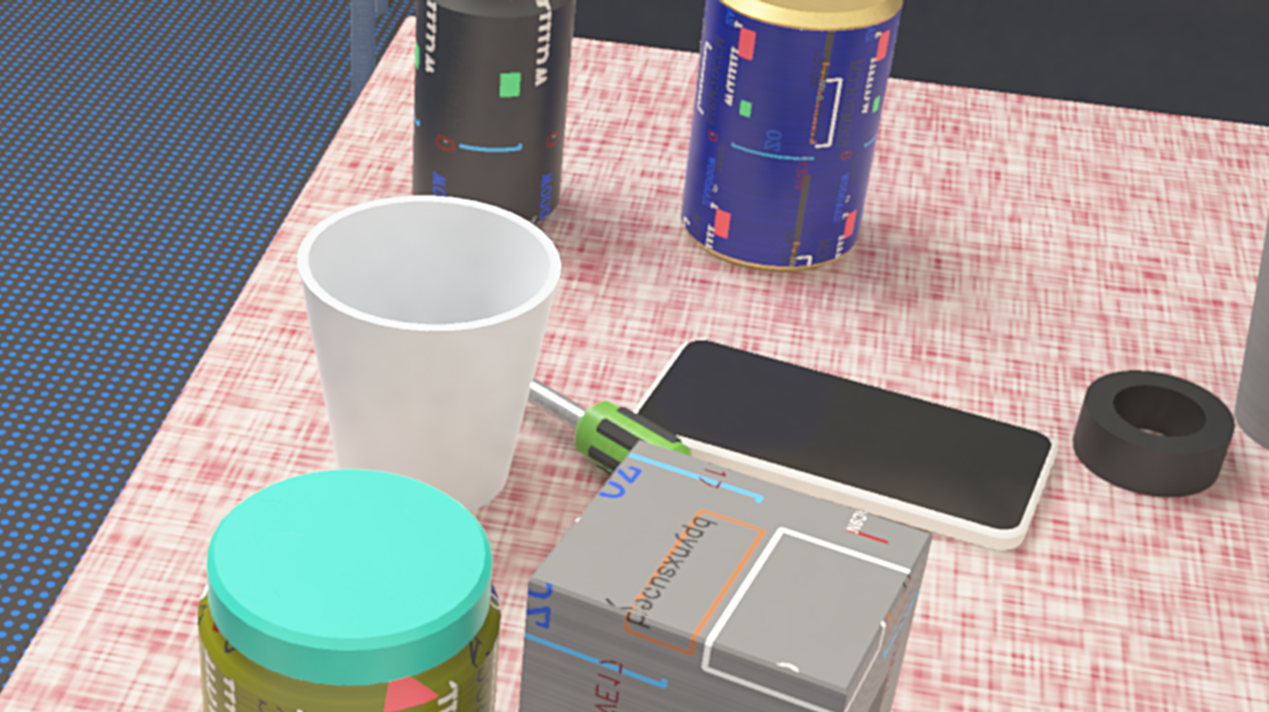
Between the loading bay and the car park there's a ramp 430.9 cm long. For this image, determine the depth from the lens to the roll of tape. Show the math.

Real size ≈ 5.0 cm
Edges: (1080, 413), (1225, 454)
Apparent size = √((1225 − 1080)² + (454 − 413)²) = 151 px
Focal length ≈ 1930 px
Distance from the camera = focal length × real size ÷ apparent size = 1930 × 5.0 ÷ 151 = 63.9 cm
